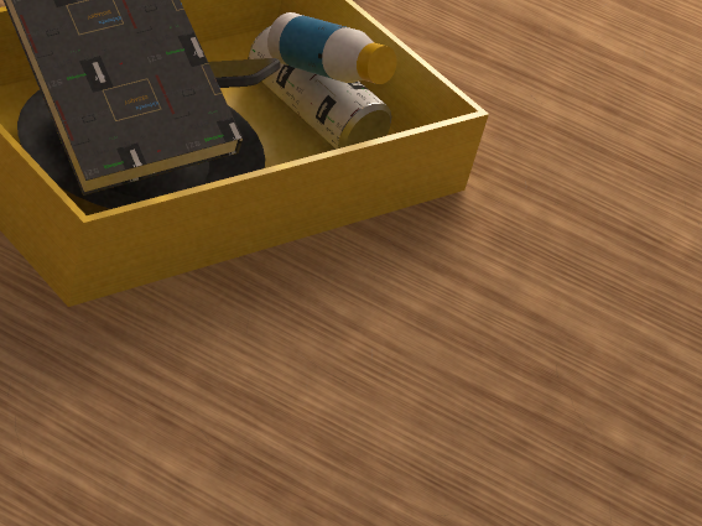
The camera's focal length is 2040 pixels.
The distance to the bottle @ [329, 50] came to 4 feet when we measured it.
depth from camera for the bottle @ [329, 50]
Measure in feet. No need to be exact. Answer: 4 feet
